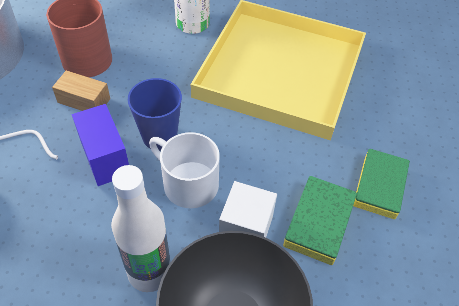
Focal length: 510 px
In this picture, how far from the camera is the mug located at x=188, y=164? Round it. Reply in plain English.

The camera sees the mug located at x=188, y=164 at a depth of 0.8 m.

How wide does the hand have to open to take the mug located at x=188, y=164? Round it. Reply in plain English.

The mug located at x=188, y=164 has a width of 0.08 m.

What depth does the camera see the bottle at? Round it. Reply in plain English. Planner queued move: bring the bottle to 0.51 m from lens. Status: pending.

Along the camera's viewing axis, the bottle is 0.55 m out.

